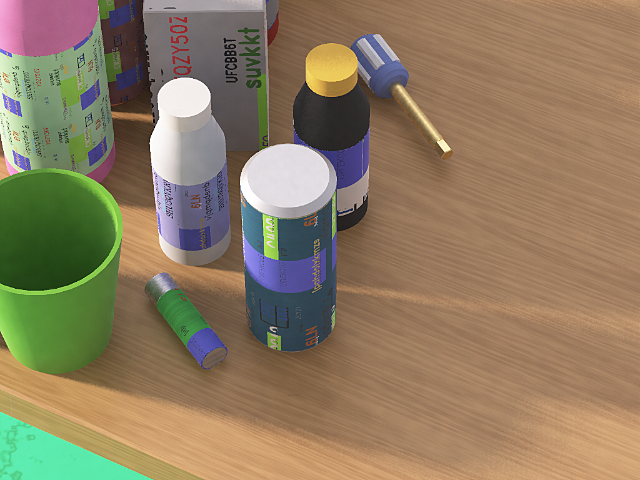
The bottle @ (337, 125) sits 125.2 centimetres from the camera.
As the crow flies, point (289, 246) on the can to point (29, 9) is 20.2 centimetres.
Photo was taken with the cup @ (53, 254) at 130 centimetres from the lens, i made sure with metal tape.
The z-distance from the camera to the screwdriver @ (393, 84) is 140.2 centimetres.
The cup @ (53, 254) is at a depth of 130 centimetres.
